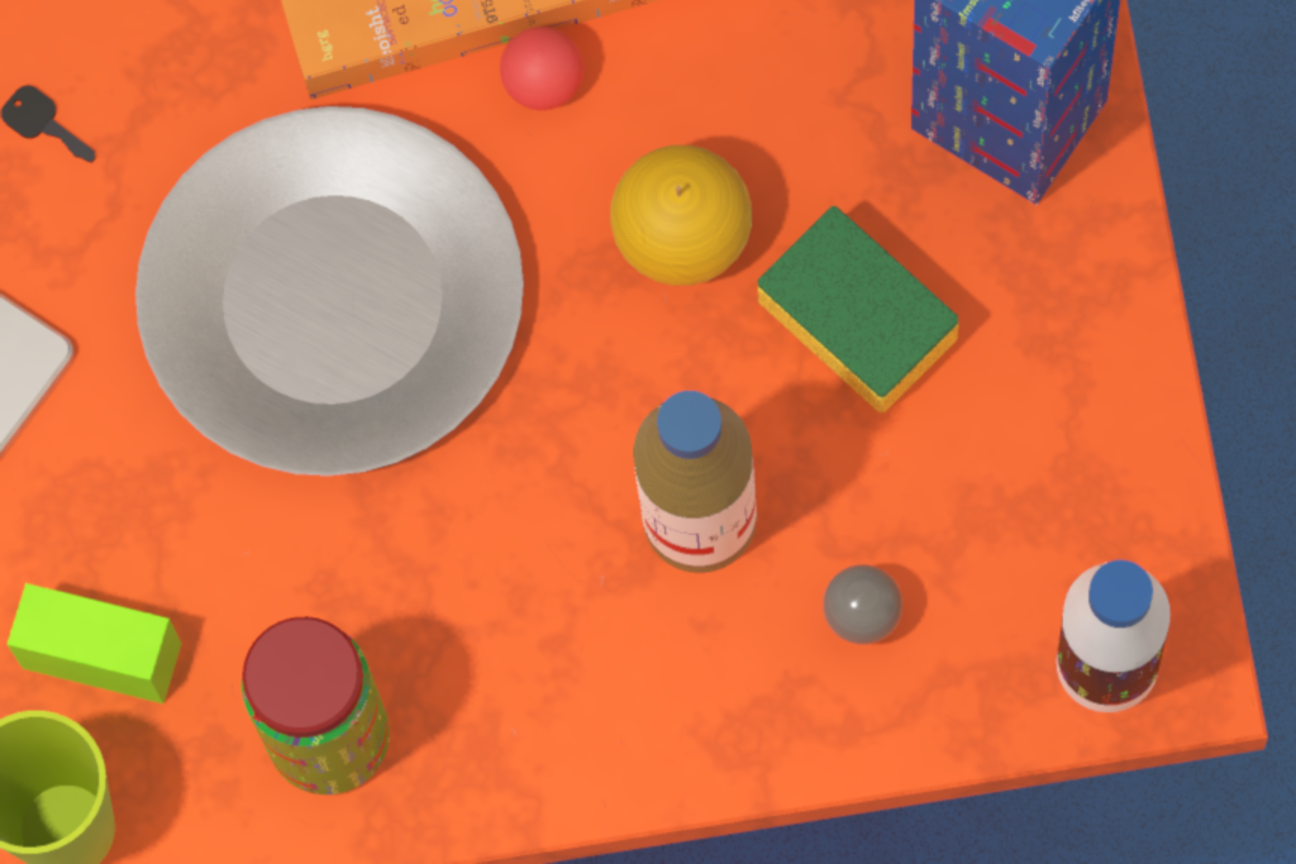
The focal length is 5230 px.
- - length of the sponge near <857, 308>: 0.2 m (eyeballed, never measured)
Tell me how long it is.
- Estimated 0.09 m.
